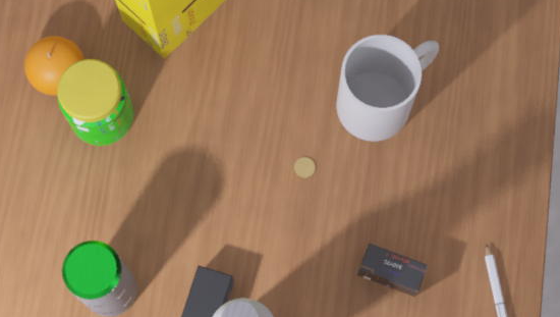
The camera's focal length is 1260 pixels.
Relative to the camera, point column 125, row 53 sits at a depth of 51.7 inches.
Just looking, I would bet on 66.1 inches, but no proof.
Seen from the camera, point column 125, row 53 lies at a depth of 51.7 inches.
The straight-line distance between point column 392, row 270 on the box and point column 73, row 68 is 14.3 inches.
